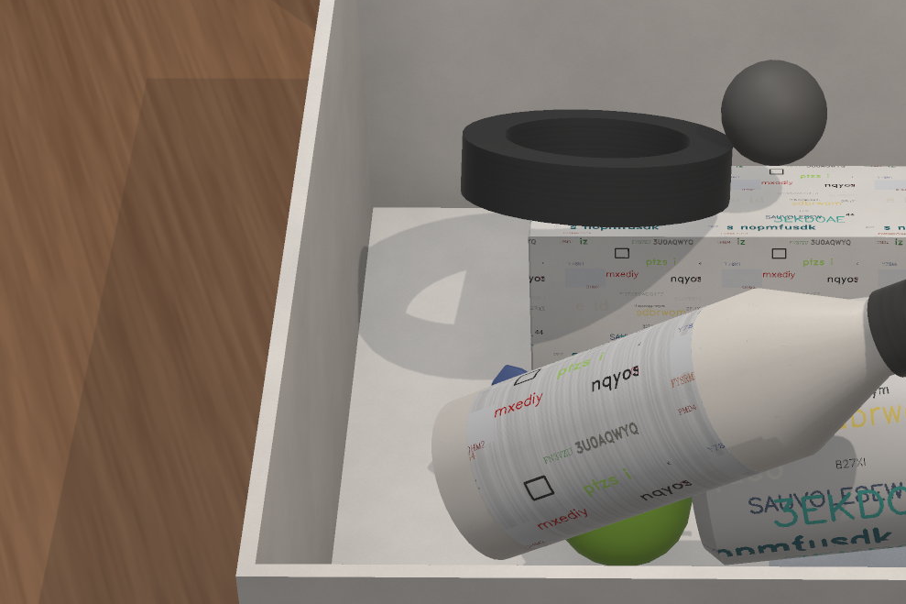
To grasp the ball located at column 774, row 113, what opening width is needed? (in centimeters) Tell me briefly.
Something like 4.2 cm.
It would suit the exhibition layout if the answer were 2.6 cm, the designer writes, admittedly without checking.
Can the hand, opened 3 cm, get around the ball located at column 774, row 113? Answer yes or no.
no
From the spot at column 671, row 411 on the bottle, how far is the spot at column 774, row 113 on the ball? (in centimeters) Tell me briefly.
Close to 26.1 cm.
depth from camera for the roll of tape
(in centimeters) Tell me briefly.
Estimated at 131.5 cm.
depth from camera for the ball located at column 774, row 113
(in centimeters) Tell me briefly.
133.8 cm, roughly.
